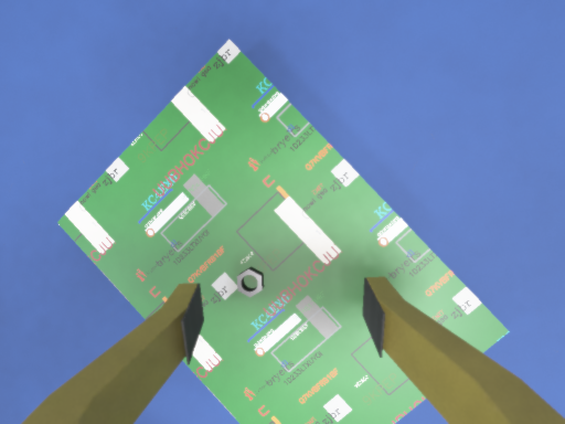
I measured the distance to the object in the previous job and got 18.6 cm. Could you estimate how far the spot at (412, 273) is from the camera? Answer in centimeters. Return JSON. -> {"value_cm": 16.9}
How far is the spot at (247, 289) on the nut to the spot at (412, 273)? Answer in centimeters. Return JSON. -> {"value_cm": 8.5}
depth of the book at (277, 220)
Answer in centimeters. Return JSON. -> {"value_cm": 17.5}
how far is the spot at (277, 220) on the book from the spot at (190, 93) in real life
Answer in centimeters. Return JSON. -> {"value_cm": 8.2}
